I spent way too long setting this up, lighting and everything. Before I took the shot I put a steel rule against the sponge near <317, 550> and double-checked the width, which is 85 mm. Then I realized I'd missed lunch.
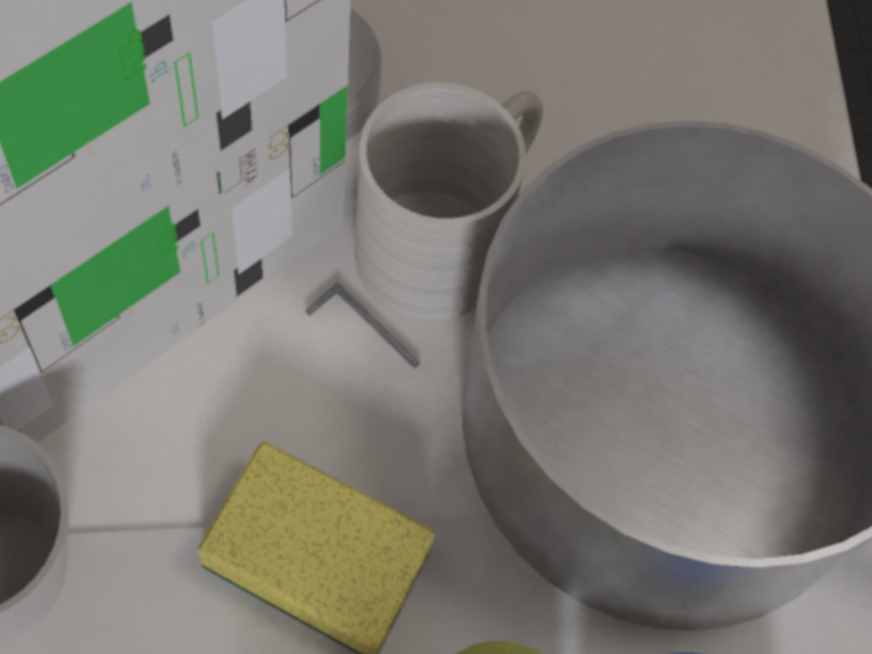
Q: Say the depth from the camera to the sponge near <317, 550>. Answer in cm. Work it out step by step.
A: True size ≈ 8.5 cm (given)
Edges: (282, 612), (349, 485)
Size in the image = √((349 − 282)² + (612 − 485)²) = 144 px
Focal length ≈ 1440 px
Distance from the camera = focal length × true size ÷ size in the image = 1440 × 8.5 ÷ 144 = 85.0 cm
